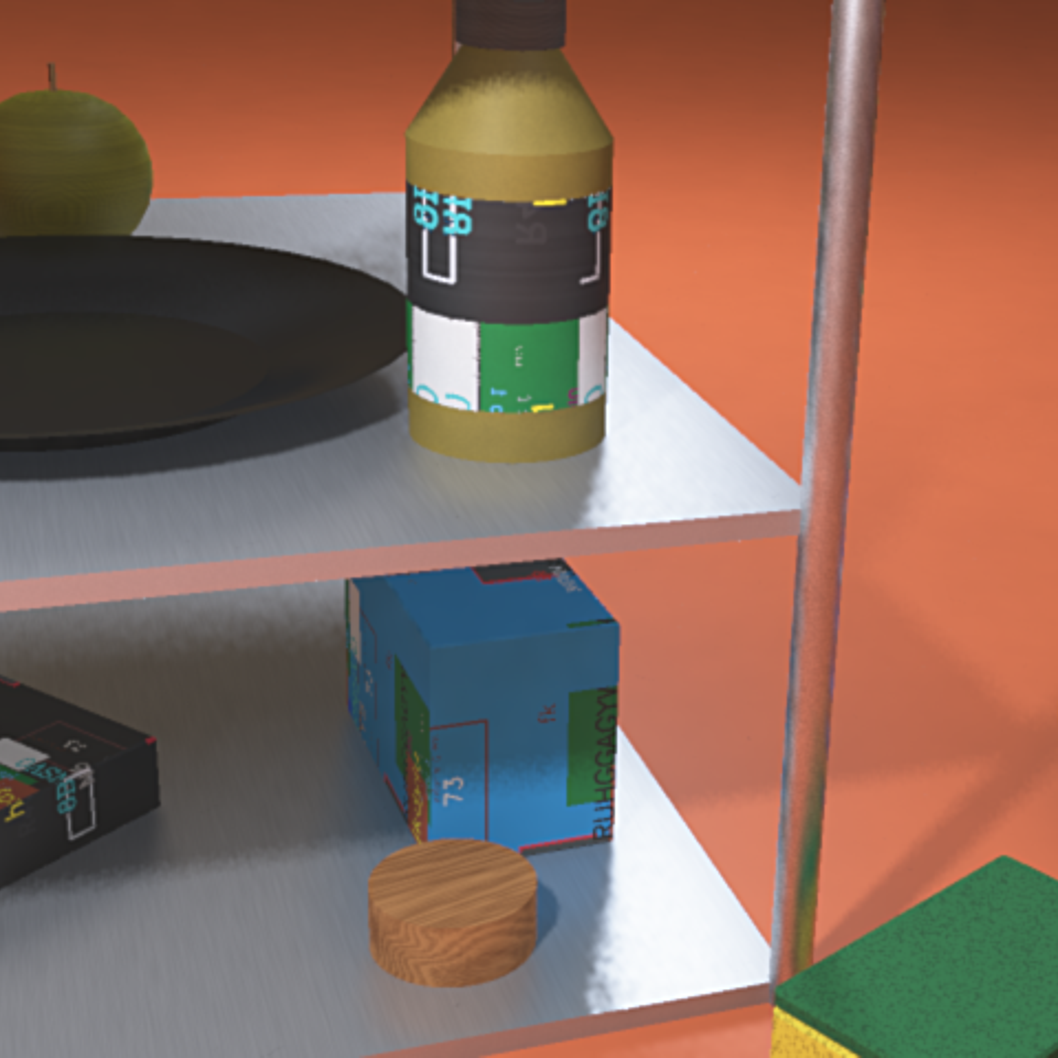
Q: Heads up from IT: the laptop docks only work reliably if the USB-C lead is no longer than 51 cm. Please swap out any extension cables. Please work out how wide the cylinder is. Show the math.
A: Distance from the camera ~ 57.8 cm
Opposite edges: (369, 912), (536, 912)
Apparent span = 536 - 369 = 167 px
Focal length ~ 1960 px
Real span = distance from the camera * apparent span / focal length = 57.8 * 167 / 1960 = 4.9 cm
